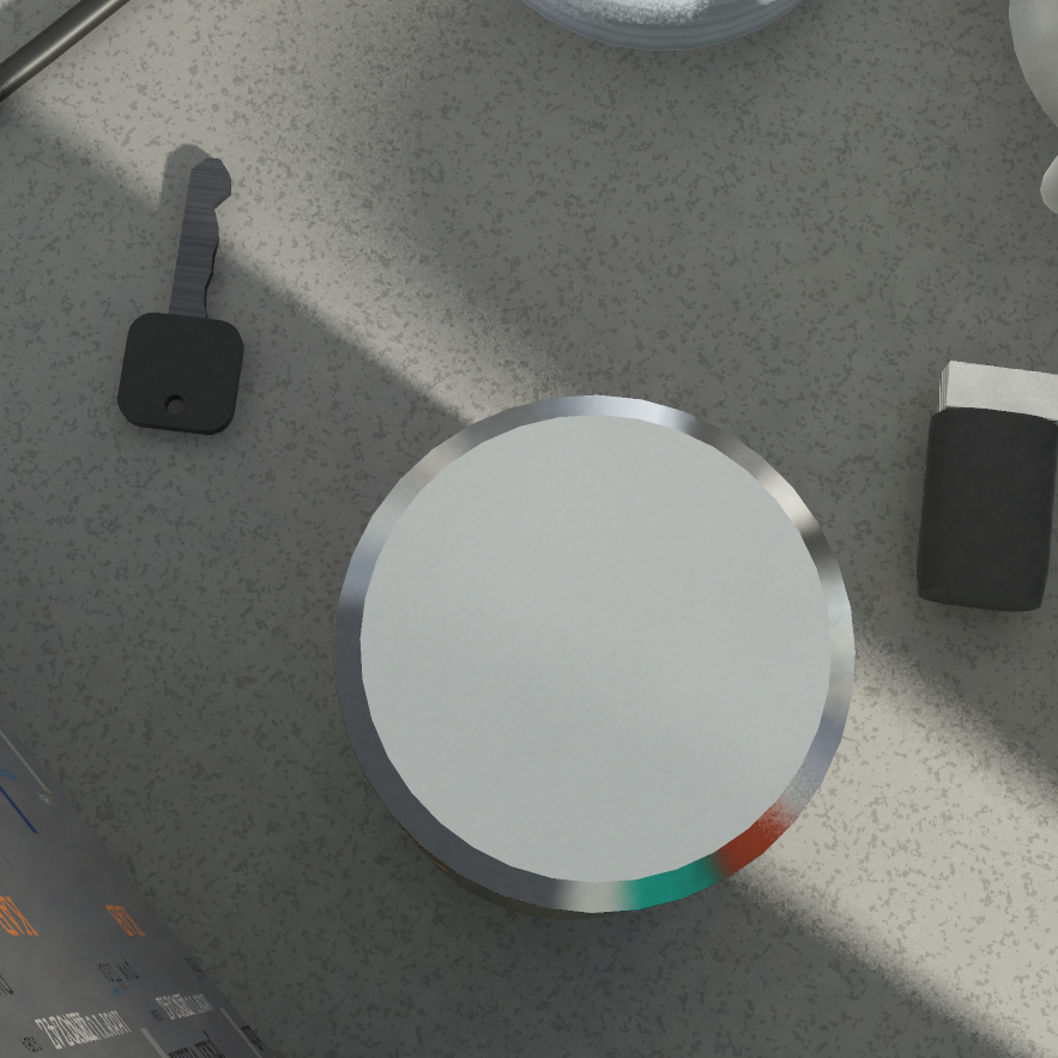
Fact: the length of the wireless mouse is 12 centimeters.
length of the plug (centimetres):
5
